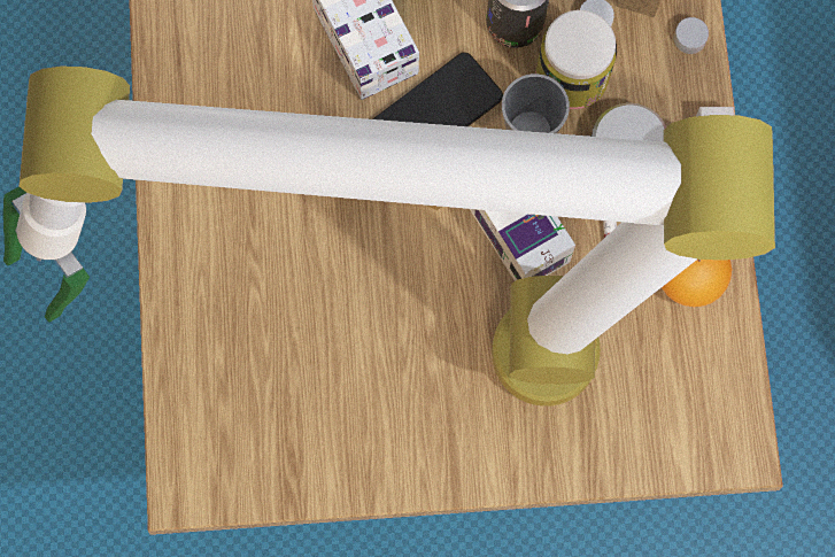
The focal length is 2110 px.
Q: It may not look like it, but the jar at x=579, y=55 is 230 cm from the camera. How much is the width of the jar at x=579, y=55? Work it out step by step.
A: Distance = 230.0 cm, as given
Edge pixels: (540, 48), (611, 69)
Span in pixels = √((611 - 540)² + (69 - 48)²) = 74 px
Real span = distance × span in pixels / focal length = 230.0 × 74 / 2110 = 8.1 cm
